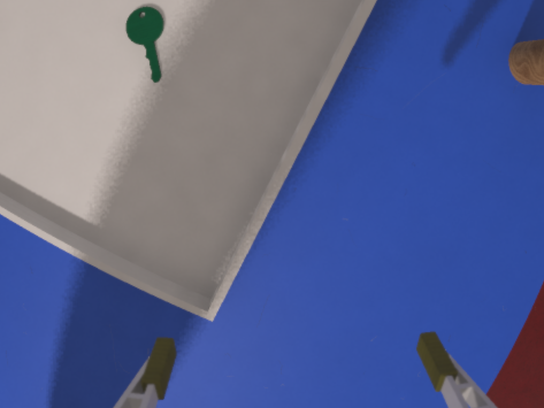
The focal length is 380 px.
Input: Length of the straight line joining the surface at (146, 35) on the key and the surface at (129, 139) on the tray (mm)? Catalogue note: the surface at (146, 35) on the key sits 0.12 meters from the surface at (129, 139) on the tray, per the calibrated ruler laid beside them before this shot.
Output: 120
